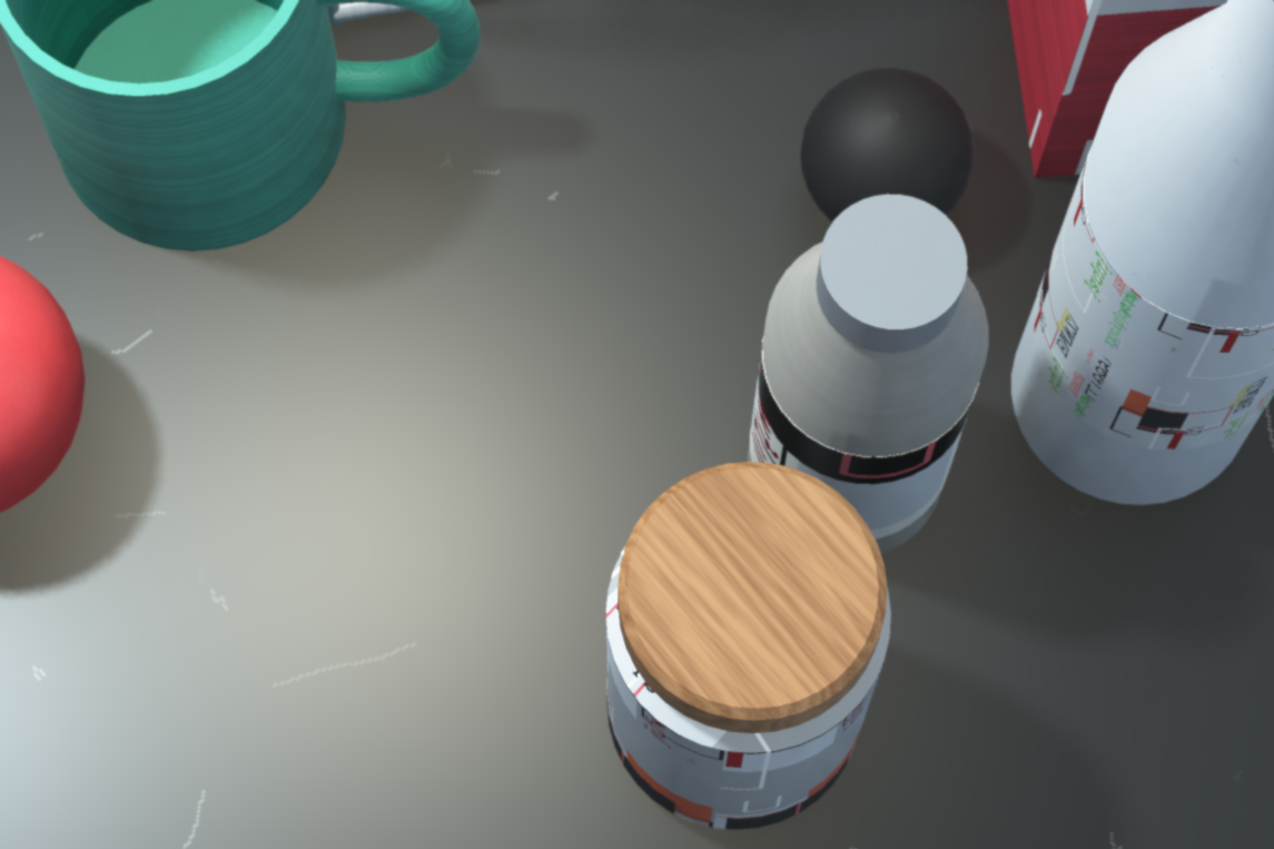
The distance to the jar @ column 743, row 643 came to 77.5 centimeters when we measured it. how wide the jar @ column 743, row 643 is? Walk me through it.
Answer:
Distance from the camera ≈ 77.5 cm (from the question)
Endpoints: (606, 645), (887, 645)
Apparent span = 887 - 606 = 281 px
Focal length ≈ 2820 px
True span = distance from the camera * apparent span / focal length = 77.5 * 281 / 2820 = 7.7 cm
